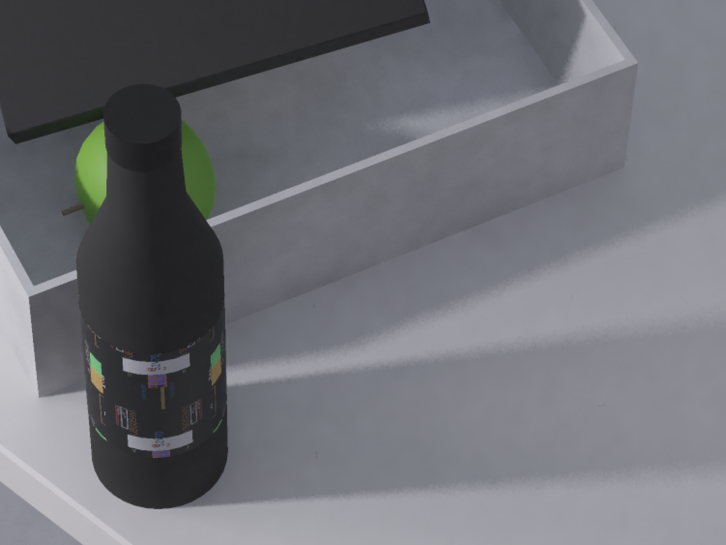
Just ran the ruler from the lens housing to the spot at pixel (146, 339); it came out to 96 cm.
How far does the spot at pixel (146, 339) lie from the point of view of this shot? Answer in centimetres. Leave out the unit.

96

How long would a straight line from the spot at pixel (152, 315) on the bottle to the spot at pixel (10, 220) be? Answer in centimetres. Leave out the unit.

16

